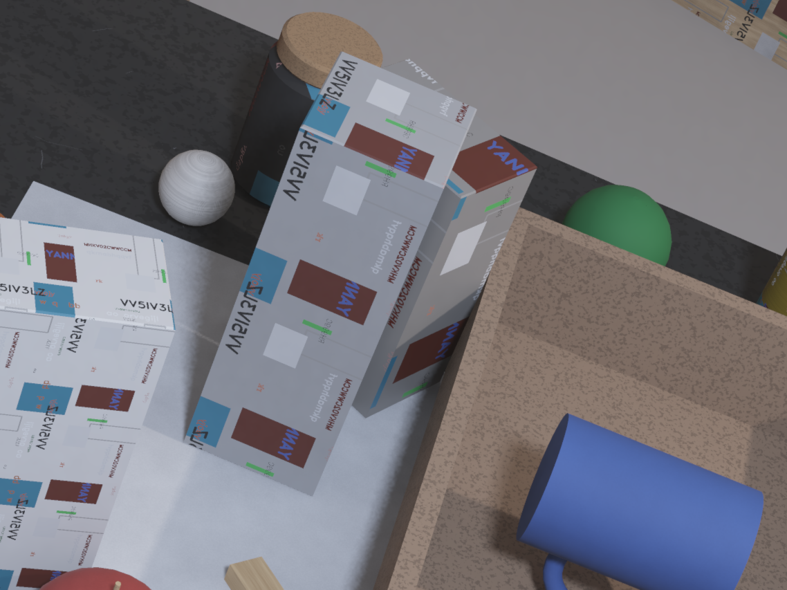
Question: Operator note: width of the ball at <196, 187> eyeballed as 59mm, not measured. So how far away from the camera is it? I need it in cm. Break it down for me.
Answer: True size ≈ 4.2 cm
Opposite edges: (160, 175), (232, 199)
Apparent size = √((232 − 160)² + (199 − 175)²) = 76 px
Focal length ≈ 2380 px
Distance from the camera = focal length × true size ÷ apparent size = 2380 × 4.2 ÷ 76 = 131.5 cm
